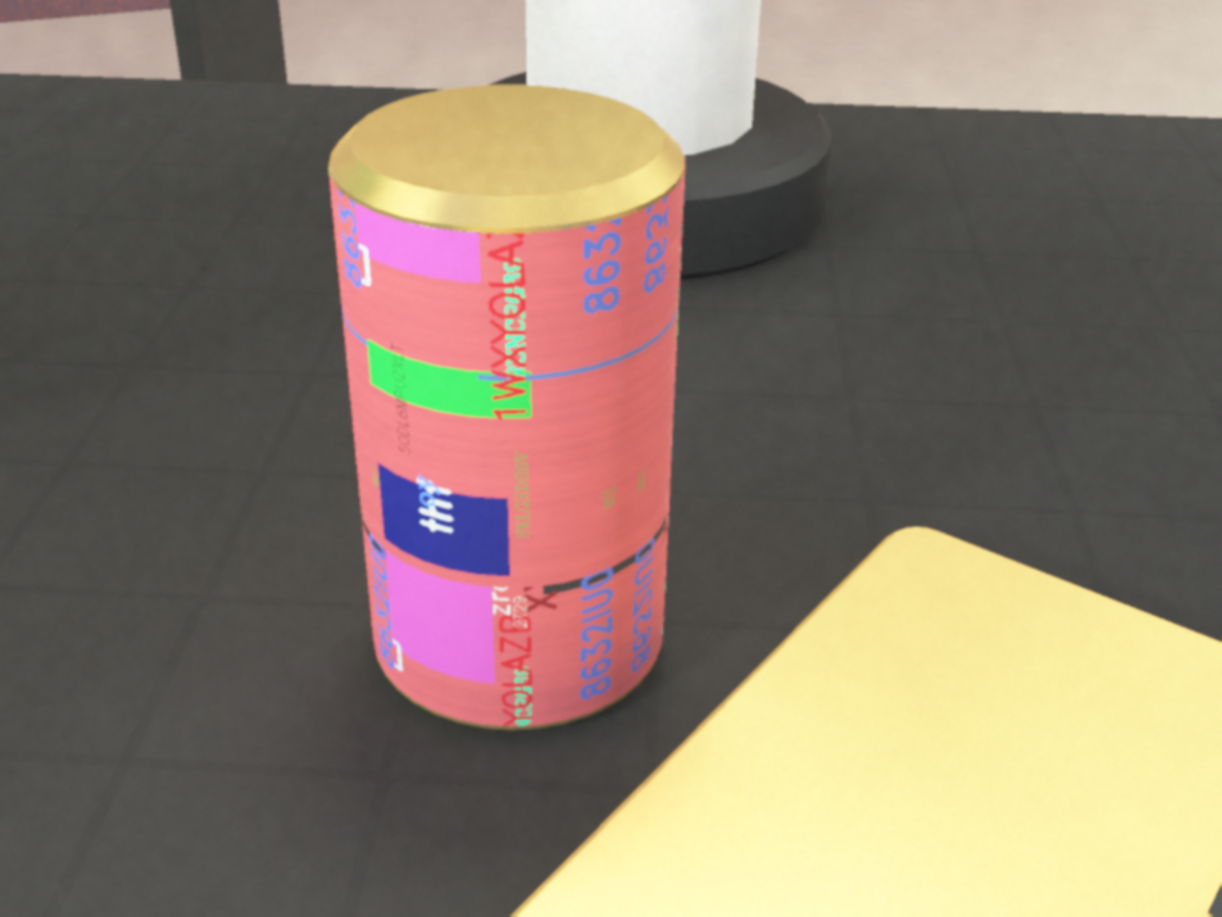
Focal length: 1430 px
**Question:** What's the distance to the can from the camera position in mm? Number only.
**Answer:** 257

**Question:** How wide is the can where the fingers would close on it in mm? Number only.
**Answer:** 63

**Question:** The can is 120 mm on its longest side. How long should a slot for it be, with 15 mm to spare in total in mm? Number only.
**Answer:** 135

